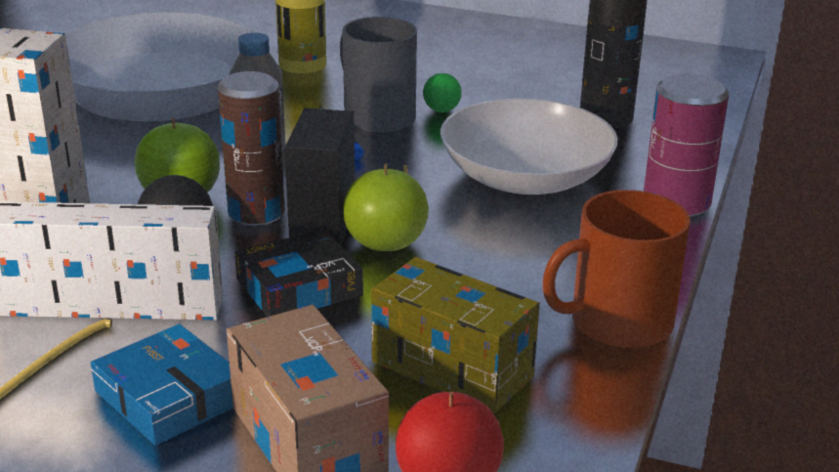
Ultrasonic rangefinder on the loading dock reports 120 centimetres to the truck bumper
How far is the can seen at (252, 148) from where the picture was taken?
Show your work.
Actual span ≈ 5.2 cm
Edge pixels: (223, 150), (281, 147)
Span in pixels = √((281 - 223)² + (150 - 147)²) = 58 px
Focal length ≈ 1220 px
Depth = focal length × actual span / span in pixels = 1220 × 5.2 / 58 = 109.4 cm
